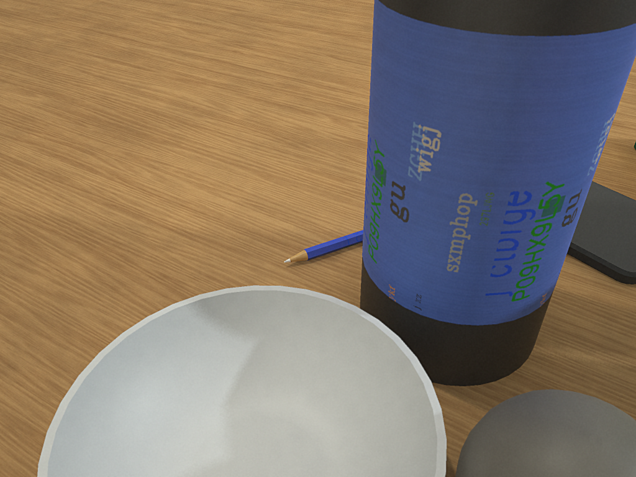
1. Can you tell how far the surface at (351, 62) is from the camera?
Around 555 mm.
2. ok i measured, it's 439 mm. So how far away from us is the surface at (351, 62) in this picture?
Depth: 439 mm.
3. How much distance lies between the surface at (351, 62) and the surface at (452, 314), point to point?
Straight line: 312 mm.
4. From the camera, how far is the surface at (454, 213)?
That's 151 mm.
